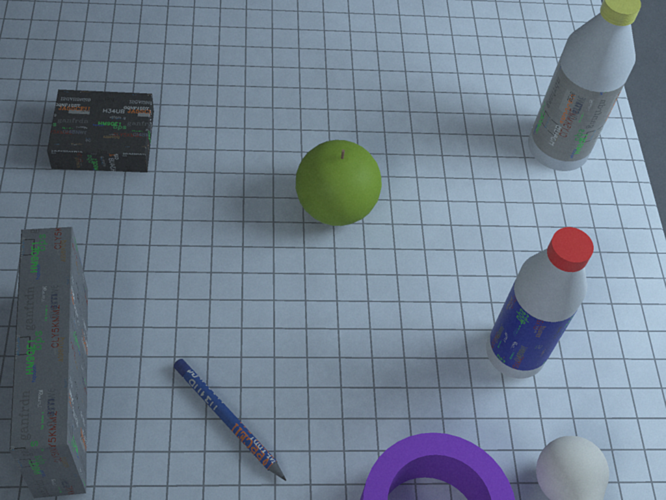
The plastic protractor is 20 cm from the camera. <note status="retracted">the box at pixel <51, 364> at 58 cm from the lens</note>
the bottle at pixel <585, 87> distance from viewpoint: 83.7 cm
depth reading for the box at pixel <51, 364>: 67.1 cm
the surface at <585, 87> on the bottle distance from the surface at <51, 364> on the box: 49.7 cm
